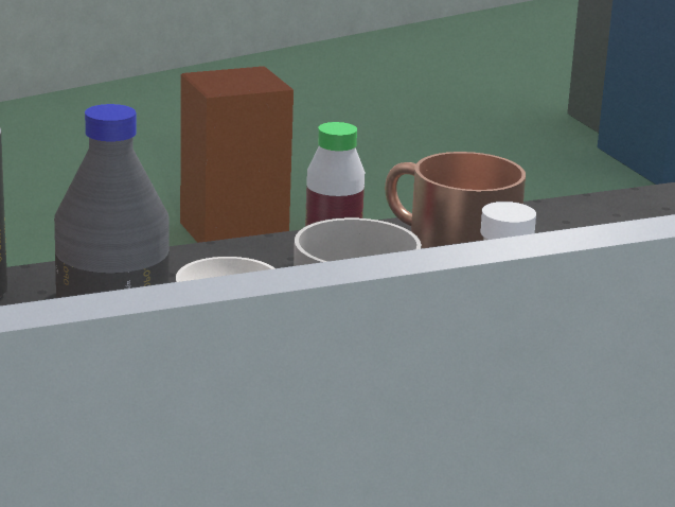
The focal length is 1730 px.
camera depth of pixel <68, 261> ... 1039 mm
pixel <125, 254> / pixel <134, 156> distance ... 59 mm
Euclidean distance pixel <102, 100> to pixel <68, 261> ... 3690 mm
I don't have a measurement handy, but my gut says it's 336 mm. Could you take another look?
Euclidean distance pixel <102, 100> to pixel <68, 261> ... 3690 mm
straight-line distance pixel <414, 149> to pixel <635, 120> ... 562 mm
